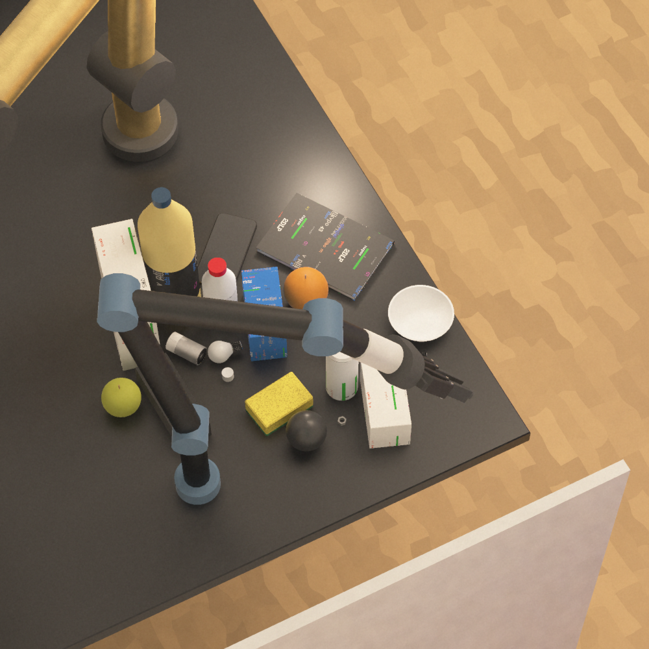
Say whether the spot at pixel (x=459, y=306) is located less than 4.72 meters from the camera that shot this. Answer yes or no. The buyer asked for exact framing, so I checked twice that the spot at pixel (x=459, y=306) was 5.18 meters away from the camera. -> No
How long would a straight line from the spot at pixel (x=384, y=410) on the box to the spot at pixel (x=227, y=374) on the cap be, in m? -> 0.36 meters
